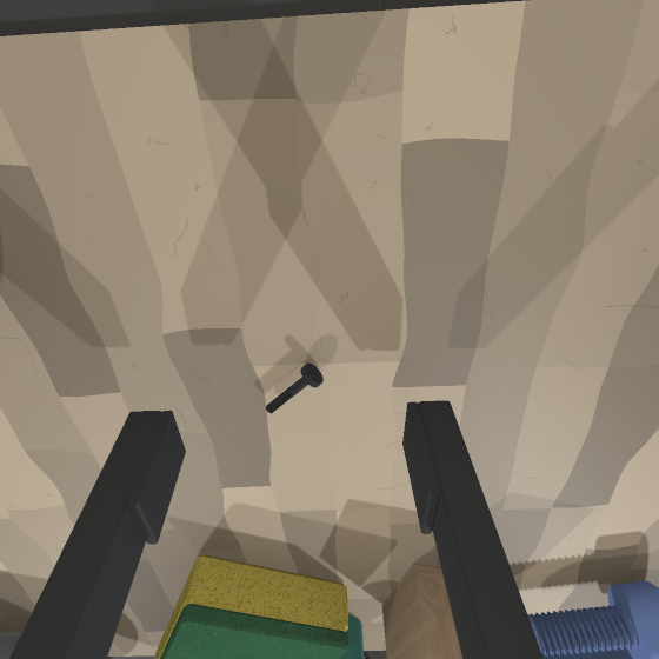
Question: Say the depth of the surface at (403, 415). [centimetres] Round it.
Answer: Around 13 centimeters.

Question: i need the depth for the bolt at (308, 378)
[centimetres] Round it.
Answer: Depth: 12 centimeters.

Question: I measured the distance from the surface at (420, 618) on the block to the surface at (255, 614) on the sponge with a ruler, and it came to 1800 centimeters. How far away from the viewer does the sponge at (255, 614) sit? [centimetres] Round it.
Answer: Around 17 centimeters.

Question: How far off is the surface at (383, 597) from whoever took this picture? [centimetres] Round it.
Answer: Maybe 20 centimeters.

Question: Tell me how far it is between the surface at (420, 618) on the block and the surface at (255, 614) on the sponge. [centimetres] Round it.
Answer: It looks closer to 6 centimeters, so I'd double-check that 1800 centimeters.

